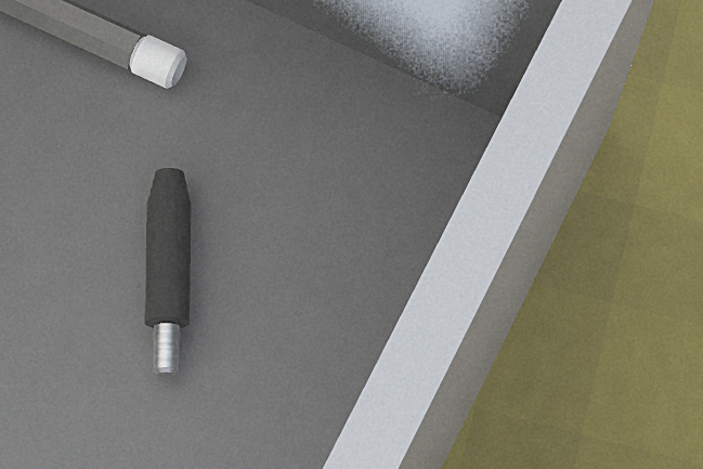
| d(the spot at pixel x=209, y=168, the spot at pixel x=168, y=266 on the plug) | 3 centimetres |
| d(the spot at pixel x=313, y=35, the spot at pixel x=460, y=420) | 10 centimetres |
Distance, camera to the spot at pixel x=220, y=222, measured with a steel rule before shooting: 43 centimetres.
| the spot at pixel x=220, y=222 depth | 43 centimetres |
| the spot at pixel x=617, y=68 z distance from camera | 37 centimetres |
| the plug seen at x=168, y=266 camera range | 42 centimetres |
